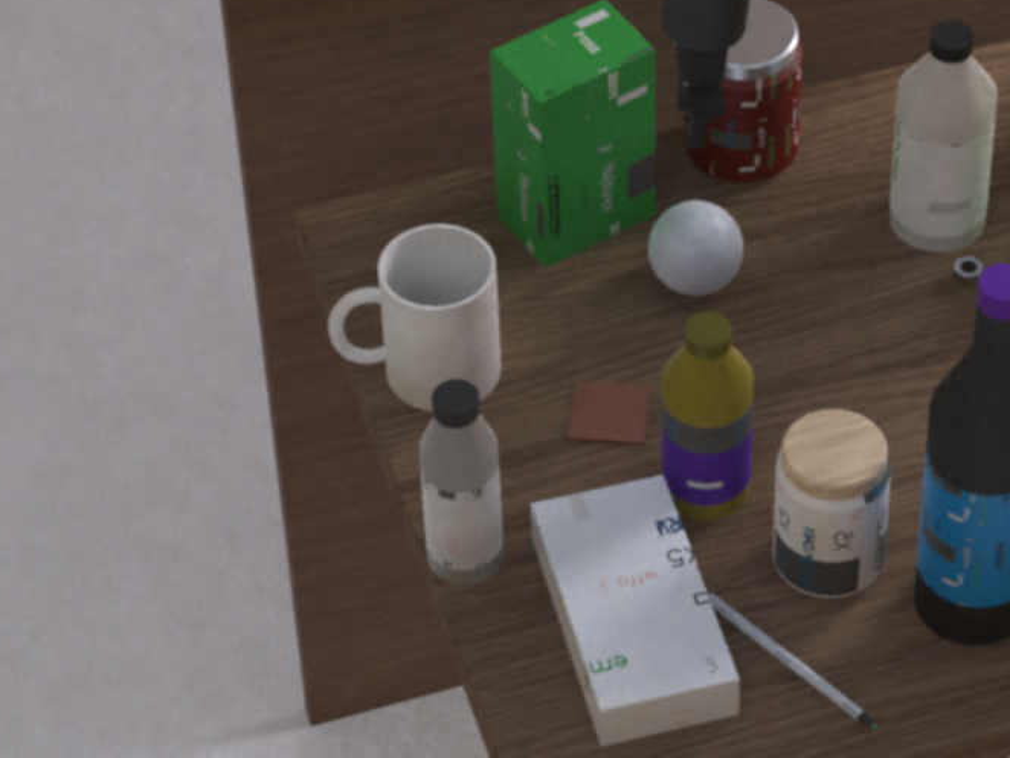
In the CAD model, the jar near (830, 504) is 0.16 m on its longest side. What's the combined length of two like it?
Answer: 0.32 m
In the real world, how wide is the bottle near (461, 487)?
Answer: 0.06 m
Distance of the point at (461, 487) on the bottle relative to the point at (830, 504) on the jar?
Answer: 0.3 m
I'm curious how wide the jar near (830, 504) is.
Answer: 0.09 m
